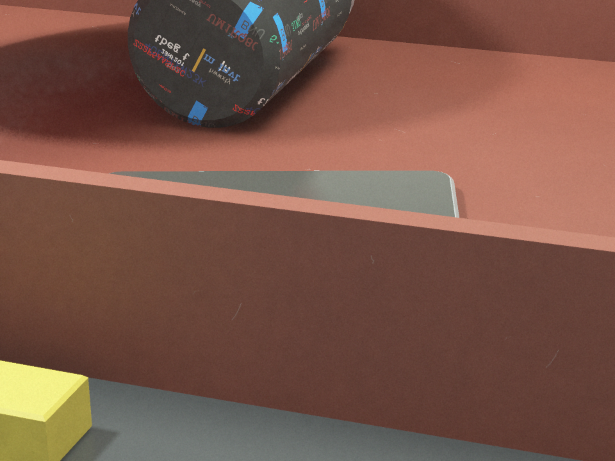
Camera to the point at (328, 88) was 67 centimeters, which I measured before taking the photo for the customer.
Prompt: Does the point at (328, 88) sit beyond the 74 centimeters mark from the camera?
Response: Nope.

